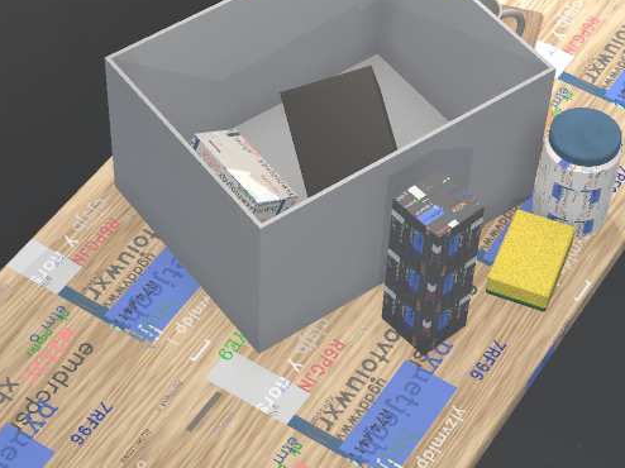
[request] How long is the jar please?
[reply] 0.5 feet or so.
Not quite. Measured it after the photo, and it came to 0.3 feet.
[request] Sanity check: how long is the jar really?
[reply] Based on your figure, 0.3 feet.
